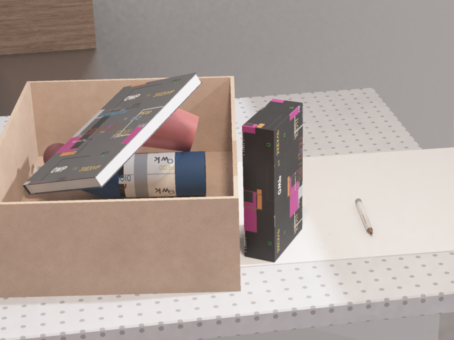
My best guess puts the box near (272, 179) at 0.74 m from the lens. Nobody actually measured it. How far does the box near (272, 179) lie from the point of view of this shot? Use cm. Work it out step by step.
True span ≈ 19.6 cm
Edges: (271, 261), (272, 99)
Span in pixels = √((272 - 271)² + (261 - 99)²) = 162 px
Focal length ≈ 1050 px
Depth = focal length × true span / span in pixels = 1050 × 19.6 / 162 = 127.0 cm
